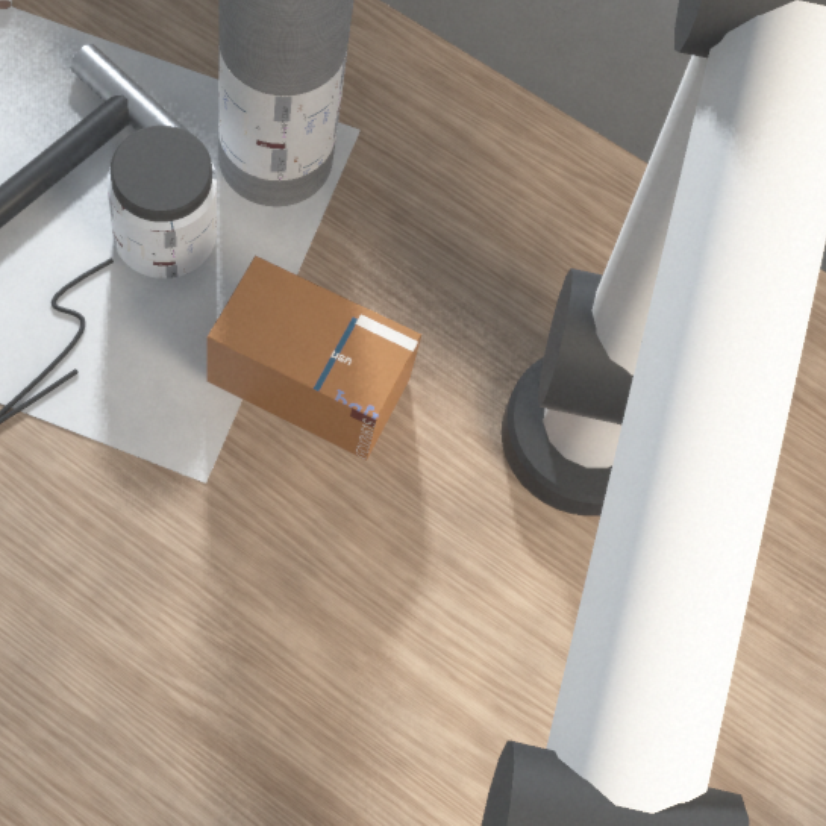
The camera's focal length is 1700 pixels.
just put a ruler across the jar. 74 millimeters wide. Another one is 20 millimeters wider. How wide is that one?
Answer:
94 millimeters
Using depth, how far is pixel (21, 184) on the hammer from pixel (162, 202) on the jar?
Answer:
~142 millimeters
